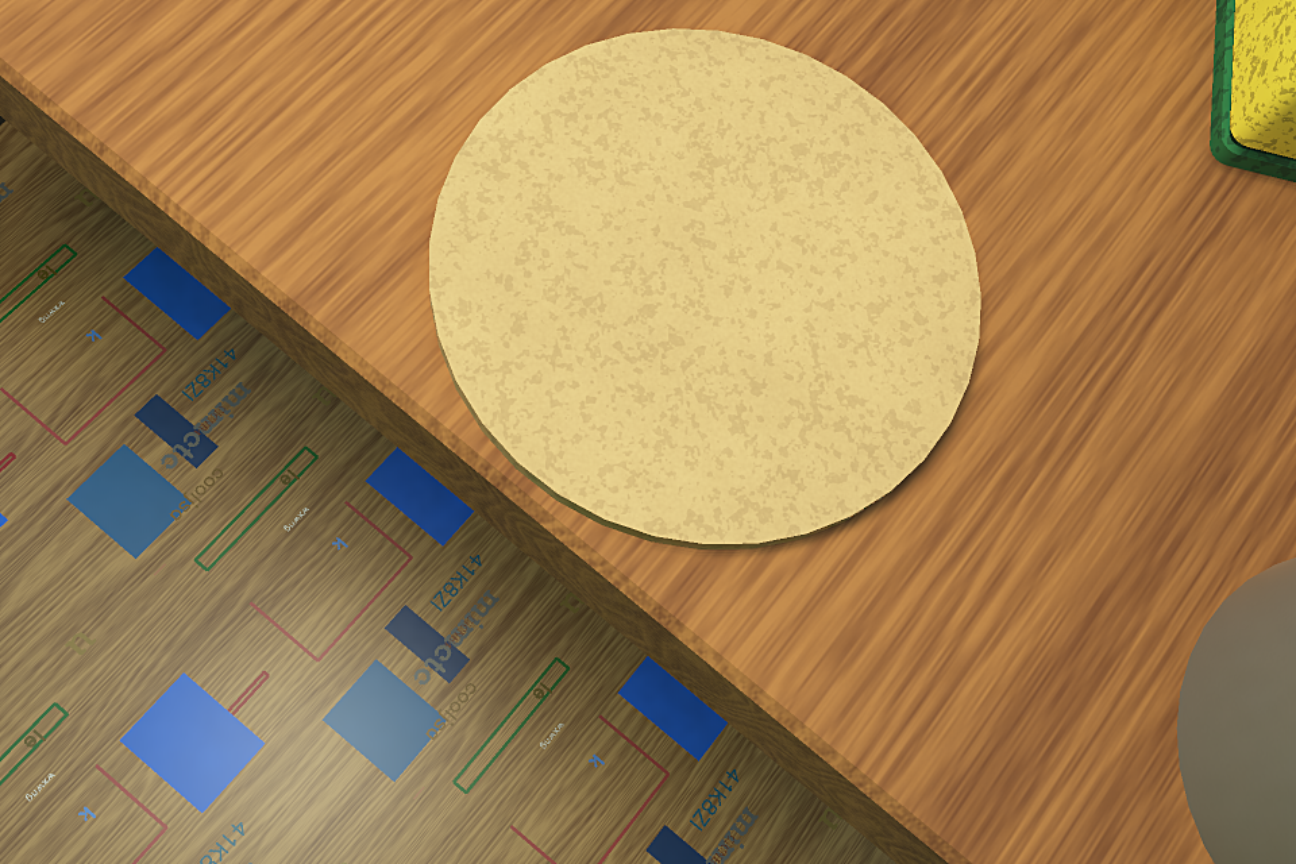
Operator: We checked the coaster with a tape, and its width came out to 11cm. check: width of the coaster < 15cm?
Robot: yes
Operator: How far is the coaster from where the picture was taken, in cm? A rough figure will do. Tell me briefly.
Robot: Seen from the camera, the coaster lies at a depth of 26cm.
